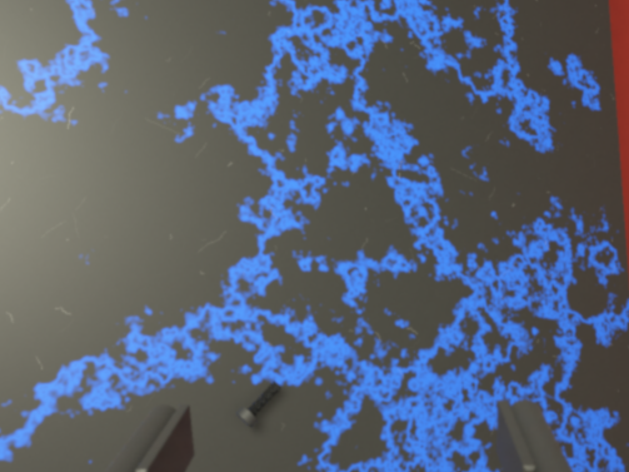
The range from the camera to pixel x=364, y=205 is 0.307m.
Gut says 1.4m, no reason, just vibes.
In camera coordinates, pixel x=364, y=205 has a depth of 0.307m.
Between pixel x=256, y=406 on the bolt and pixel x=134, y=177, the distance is 0.116m.
